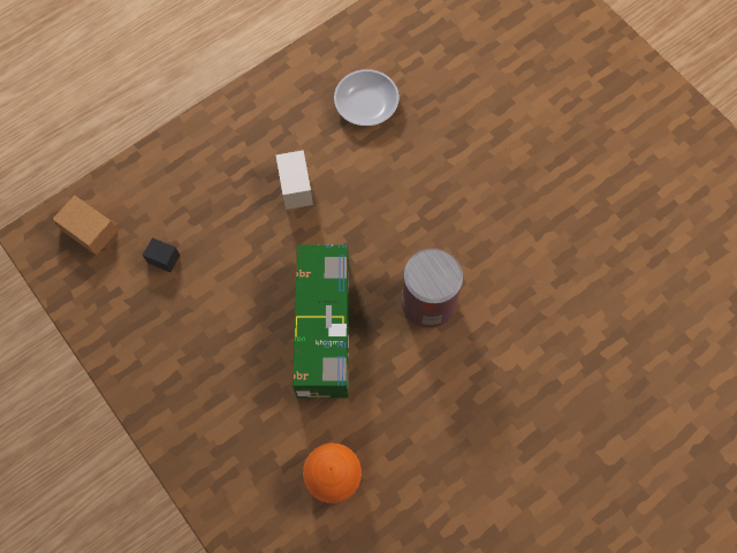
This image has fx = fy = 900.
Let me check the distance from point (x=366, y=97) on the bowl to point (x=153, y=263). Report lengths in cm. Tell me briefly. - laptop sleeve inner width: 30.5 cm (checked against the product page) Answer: About 39.8 centimeters apart.
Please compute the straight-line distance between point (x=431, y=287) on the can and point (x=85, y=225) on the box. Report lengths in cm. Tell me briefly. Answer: They're about 48.8 centimeters apart.
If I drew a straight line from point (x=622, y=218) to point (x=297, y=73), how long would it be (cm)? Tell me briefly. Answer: Roughly 52.4 centimeters.
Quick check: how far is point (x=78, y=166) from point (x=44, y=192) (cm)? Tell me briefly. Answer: Close to 10.8 centimeters.
